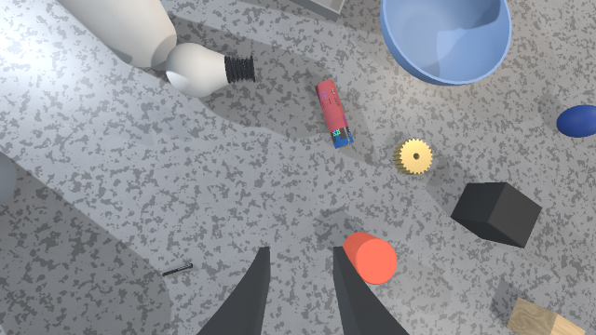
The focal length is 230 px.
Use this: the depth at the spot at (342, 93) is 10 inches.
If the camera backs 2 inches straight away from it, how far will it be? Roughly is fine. That would be 12 inches.
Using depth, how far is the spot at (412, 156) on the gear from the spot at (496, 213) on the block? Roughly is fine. 4 inches
